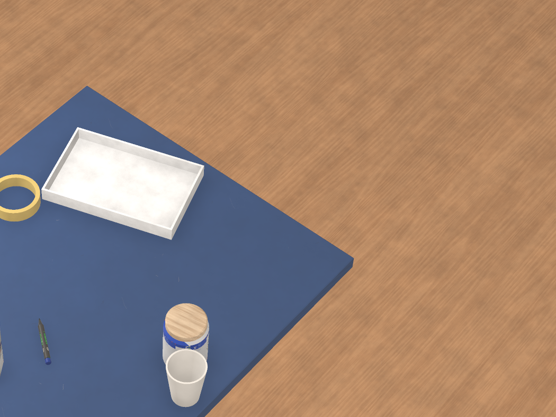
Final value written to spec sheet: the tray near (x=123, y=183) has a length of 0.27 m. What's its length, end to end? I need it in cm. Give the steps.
True size ≈ 27.0 cm (from the question)
No estimate is needed, so the answer is 27.0 cm.
